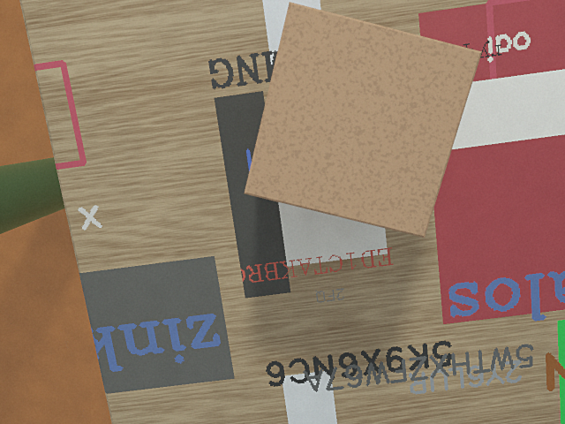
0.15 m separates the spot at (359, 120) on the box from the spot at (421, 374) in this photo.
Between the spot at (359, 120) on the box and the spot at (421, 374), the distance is 0.15 m.
